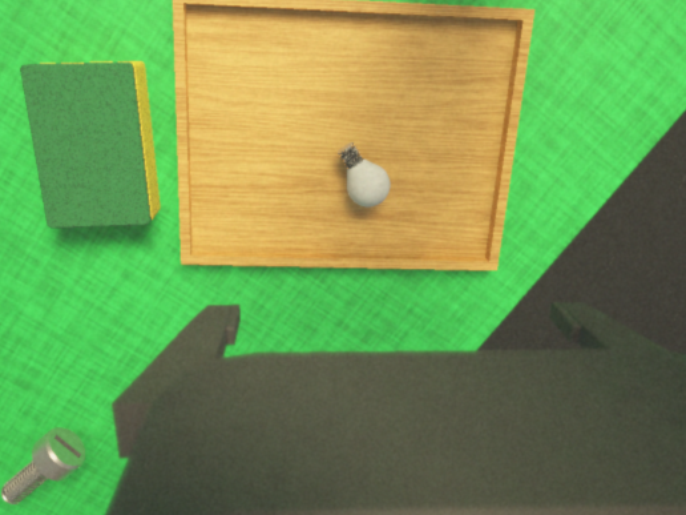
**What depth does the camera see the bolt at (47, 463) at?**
about 445 millimetres

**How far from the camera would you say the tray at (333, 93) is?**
about 406 millimetres

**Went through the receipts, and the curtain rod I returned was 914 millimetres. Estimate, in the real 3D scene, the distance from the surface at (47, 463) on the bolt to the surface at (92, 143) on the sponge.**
about 254 millimetres

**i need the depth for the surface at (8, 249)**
about 423 millimetres

